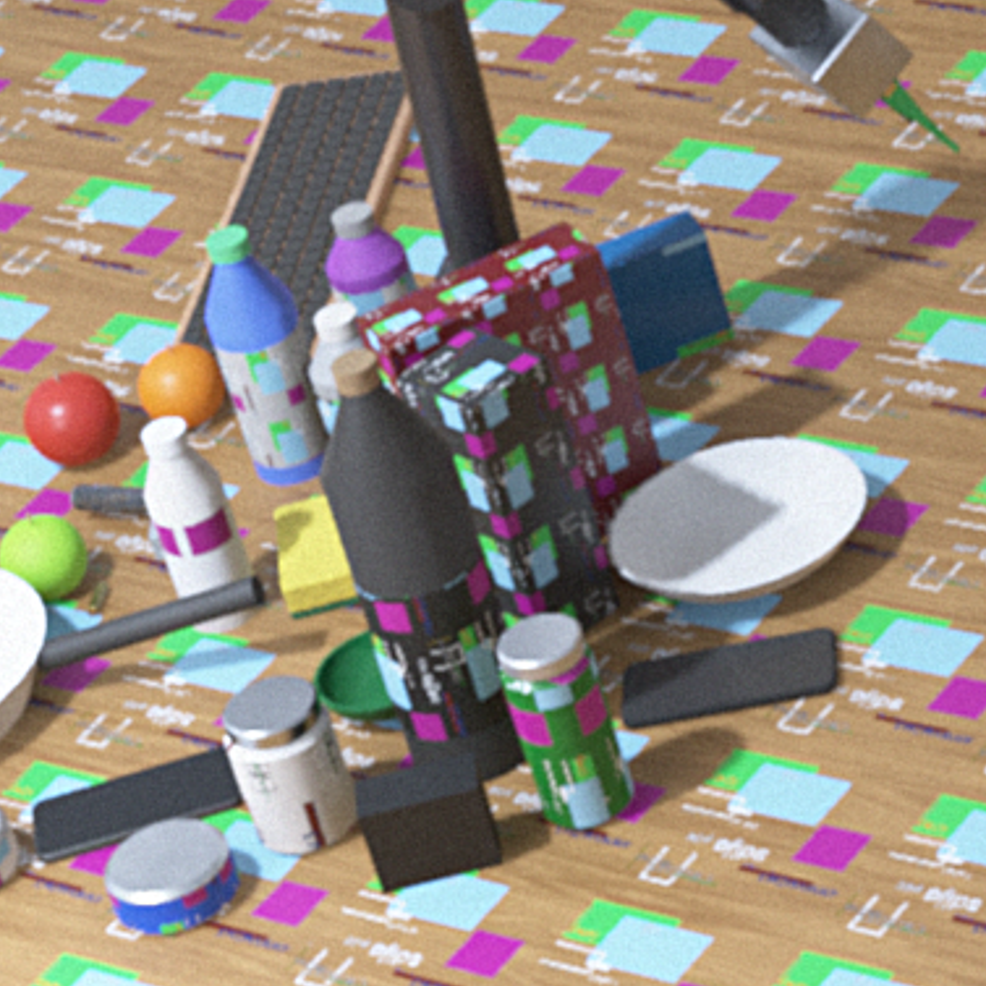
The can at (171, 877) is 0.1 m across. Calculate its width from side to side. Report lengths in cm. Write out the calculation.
Real size = 10.0 cm, as given
Answer: 10.0 cm
